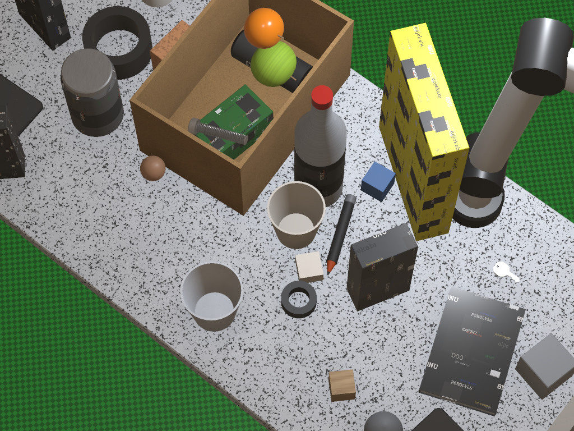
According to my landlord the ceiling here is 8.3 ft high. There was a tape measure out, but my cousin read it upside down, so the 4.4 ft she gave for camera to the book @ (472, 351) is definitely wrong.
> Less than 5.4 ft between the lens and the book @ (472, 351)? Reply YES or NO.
NO
